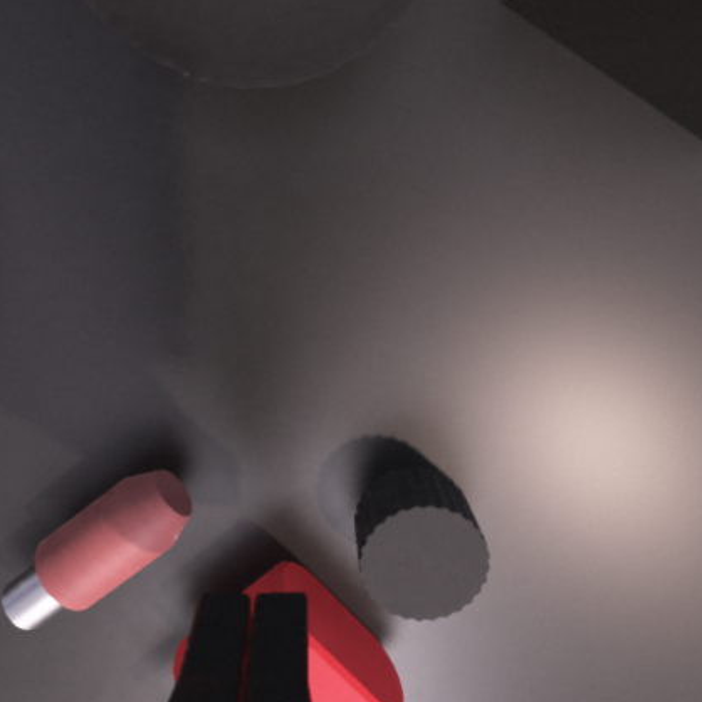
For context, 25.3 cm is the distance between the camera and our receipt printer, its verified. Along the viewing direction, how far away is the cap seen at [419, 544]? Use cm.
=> 12.8 centimetres
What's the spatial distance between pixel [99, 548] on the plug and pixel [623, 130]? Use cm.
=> 12.5 centimetres
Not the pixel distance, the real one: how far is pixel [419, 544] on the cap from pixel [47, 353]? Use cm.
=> 8.2 centimetres
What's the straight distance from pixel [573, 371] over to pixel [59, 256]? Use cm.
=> 10.4 centimetres
